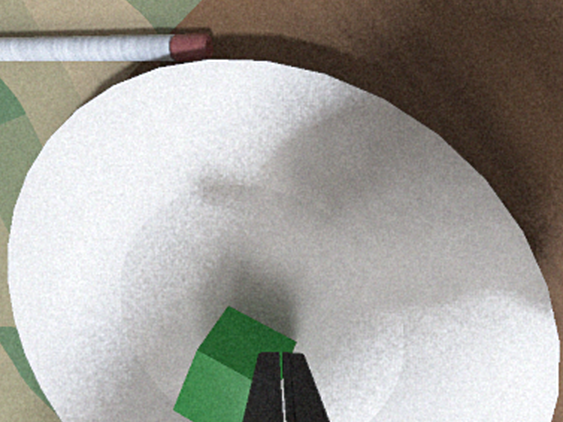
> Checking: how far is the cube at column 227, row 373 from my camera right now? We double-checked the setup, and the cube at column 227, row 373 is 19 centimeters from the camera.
19 centimeters
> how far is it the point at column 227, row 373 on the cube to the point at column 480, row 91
14.1 centimeters
